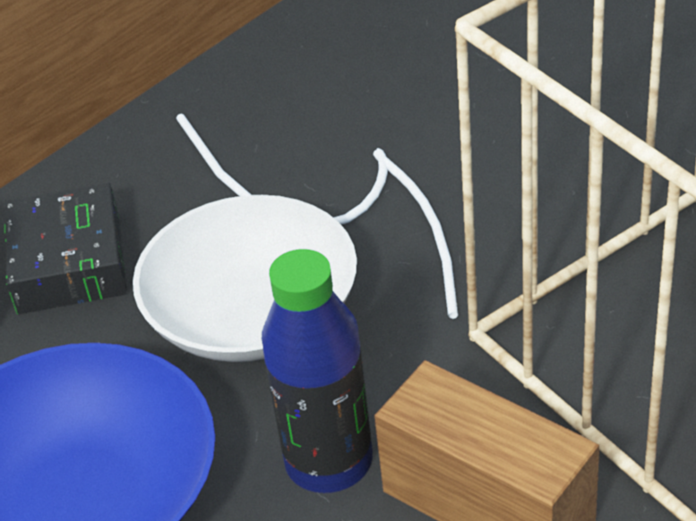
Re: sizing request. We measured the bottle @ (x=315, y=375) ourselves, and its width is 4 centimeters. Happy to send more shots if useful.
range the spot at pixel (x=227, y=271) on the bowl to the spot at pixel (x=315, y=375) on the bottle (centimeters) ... 17
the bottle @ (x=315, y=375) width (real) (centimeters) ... 4
